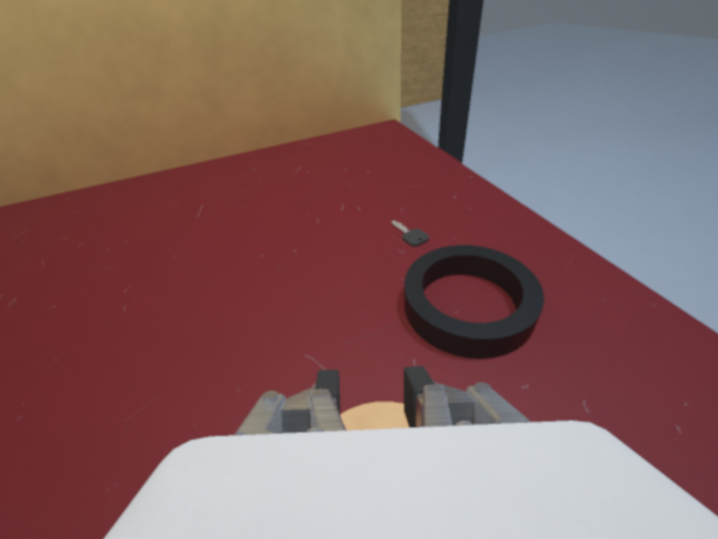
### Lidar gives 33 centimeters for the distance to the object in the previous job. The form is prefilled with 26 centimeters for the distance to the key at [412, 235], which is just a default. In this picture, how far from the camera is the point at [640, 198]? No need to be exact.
147 centimeters

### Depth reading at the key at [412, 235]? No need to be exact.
36 centimeters

